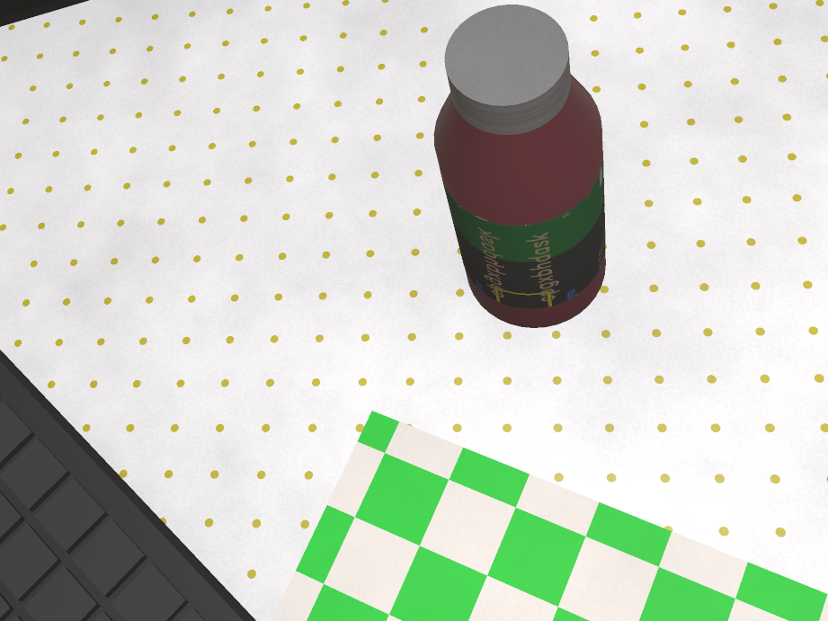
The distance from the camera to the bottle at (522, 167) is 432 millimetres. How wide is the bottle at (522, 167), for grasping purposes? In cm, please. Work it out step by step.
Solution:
Distance from the camera = 43.2 cm (from the question)
Edge pixels: (440, 169), (602, 162)
Size in pixels = sqrt((602 - 440)^2 + (169 - 162)^2) = 162 px
Focal length: about 1240 px
Real size = distance from the camera * size in pixels / focal length = 43.2 * 162 / 1240 = 5.6 cm
